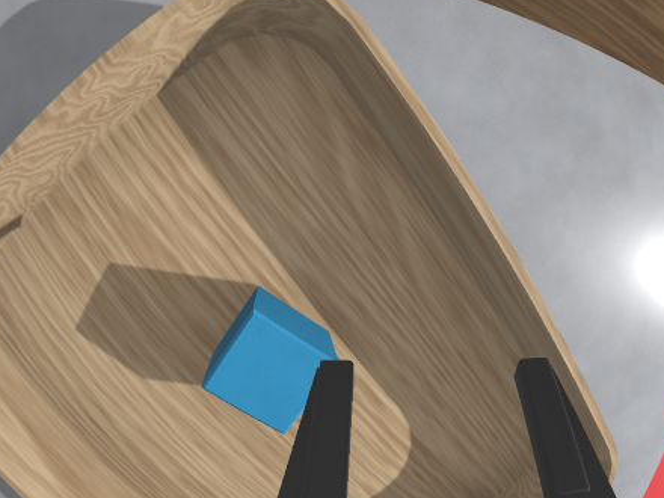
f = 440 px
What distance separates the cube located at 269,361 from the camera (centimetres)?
14.7

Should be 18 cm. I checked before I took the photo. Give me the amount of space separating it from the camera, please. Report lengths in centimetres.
18

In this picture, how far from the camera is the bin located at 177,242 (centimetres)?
21.1

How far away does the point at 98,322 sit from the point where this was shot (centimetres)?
21.2

